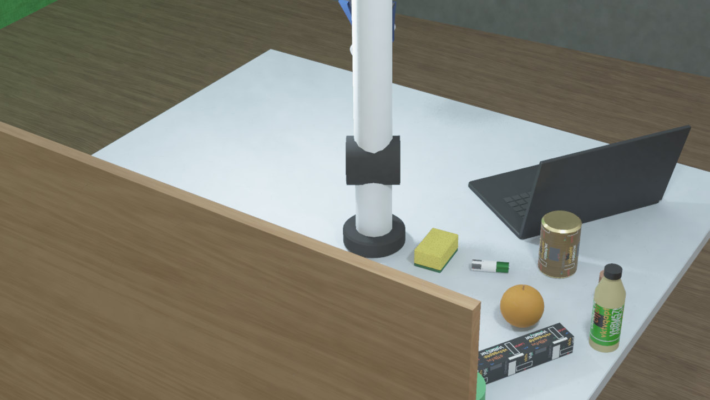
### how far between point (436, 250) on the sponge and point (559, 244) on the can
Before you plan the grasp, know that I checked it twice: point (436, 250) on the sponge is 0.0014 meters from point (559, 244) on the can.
Roughly 0.23 meters. The 0.0014 meters figure must have the wrong number or unit.

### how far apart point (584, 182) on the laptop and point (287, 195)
That's roughly 0.63 meters.

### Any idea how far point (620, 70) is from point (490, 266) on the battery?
2.91 meters

